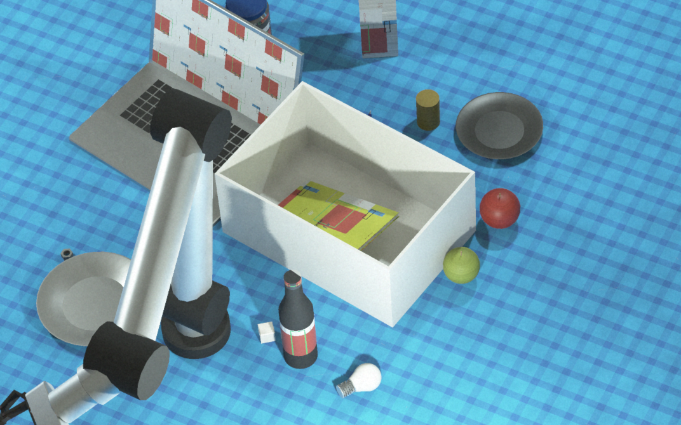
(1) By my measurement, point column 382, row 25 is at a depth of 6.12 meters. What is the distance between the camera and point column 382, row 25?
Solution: 6.12 meters
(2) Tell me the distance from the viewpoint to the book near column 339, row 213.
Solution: 5.85 meters
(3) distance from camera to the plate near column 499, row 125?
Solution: 6.06 meters
